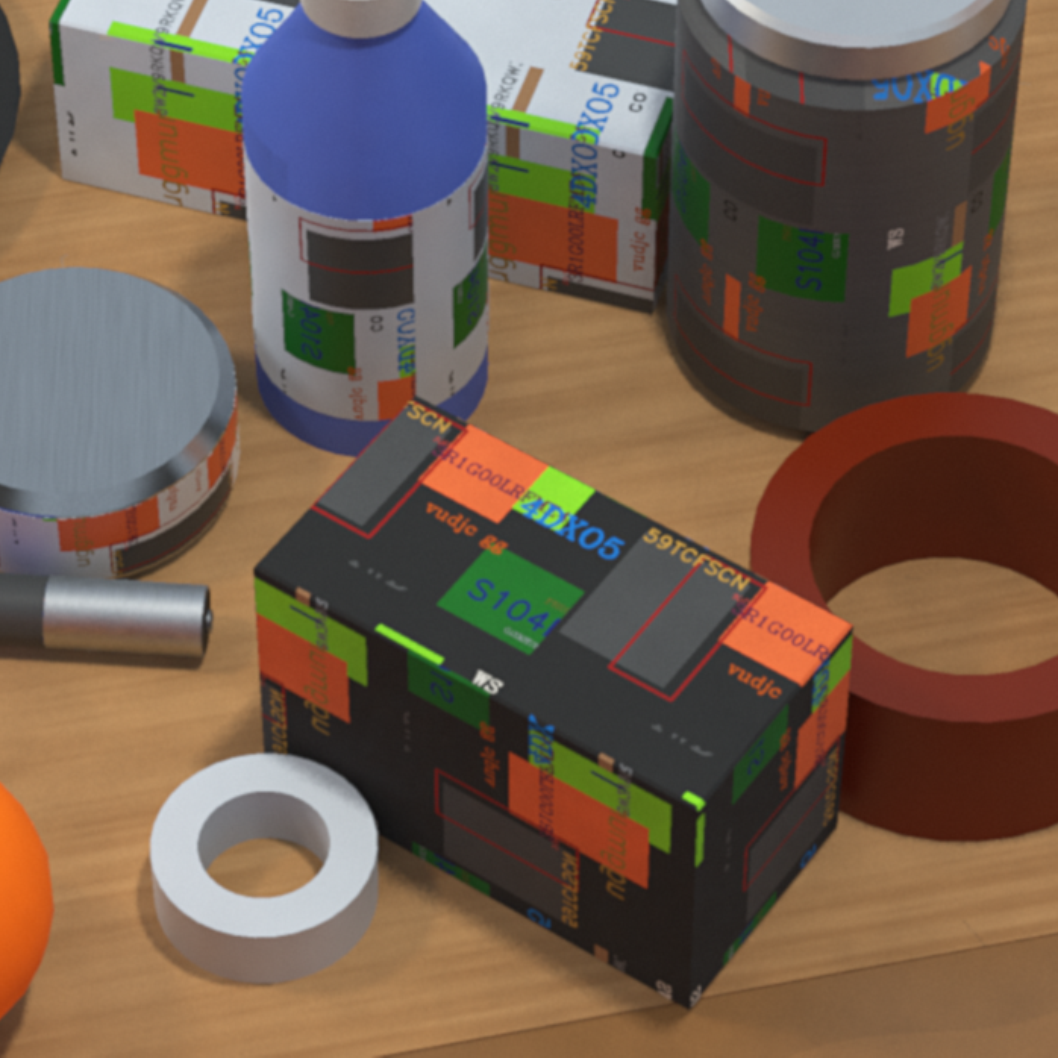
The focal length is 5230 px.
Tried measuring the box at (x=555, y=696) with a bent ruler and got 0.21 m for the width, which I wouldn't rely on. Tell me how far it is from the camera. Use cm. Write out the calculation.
Physical size ≈ 10.3 cm
Endpoints: (446, 872), (646, 517)
Apparent size = √((646 - 446)² + (872 - 517)²) = 407 px
Distance from the camera = focal length × physical size / apparent size = 5230 × 10.3 / 407 = 132.4 cm
